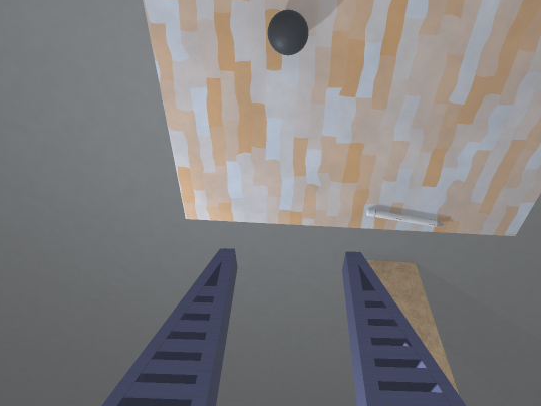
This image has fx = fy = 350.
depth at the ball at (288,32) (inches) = 13.5
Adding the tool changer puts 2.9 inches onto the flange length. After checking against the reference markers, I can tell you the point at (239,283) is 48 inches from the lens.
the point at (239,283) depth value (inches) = 48
